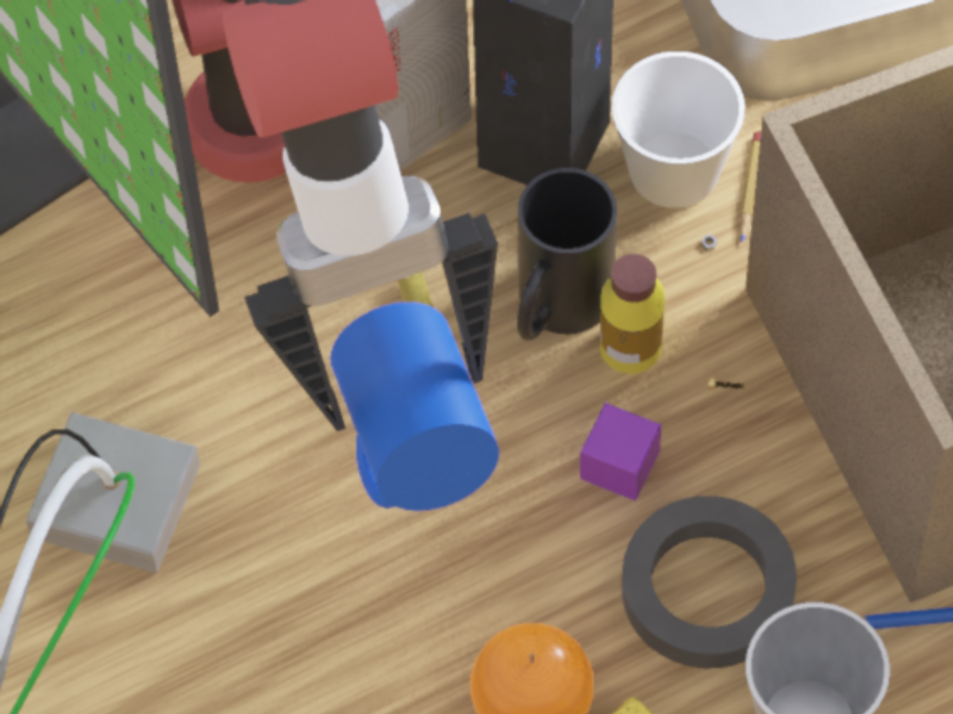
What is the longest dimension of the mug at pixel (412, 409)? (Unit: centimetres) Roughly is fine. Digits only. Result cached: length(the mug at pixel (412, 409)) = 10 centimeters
10
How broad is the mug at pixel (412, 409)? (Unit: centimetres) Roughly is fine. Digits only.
6
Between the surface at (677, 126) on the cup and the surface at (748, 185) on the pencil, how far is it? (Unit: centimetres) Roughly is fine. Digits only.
6
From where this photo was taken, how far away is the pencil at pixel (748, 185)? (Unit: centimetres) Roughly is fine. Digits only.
196
